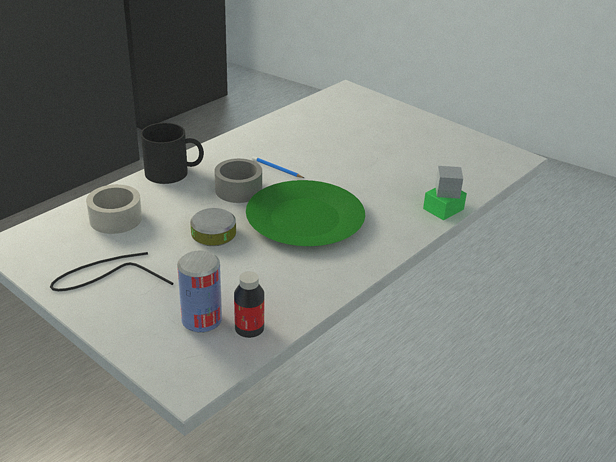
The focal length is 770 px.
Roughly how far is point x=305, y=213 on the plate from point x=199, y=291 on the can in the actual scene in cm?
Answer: 40.1 centimeters
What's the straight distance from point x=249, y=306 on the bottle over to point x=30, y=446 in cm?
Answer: 131.6 centimeters
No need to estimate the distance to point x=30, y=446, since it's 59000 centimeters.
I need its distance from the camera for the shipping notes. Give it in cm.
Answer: Roughly 220.5 centimeters. The 59000 centimeters figure must have the wrong number or unit.
